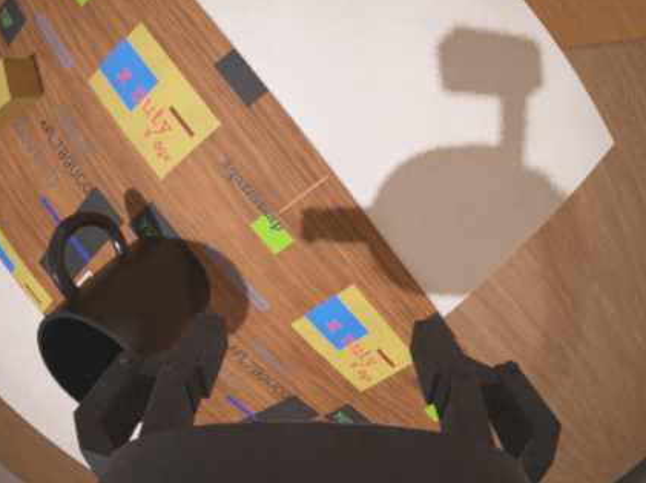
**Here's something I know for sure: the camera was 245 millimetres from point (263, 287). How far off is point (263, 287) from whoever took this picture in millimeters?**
The answer is 245 millimetres.

